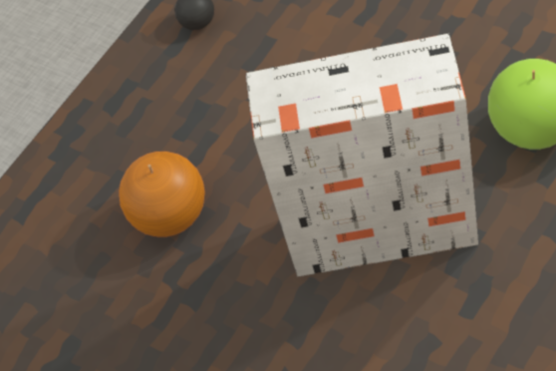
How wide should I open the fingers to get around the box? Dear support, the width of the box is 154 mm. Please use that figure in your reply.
154 mm

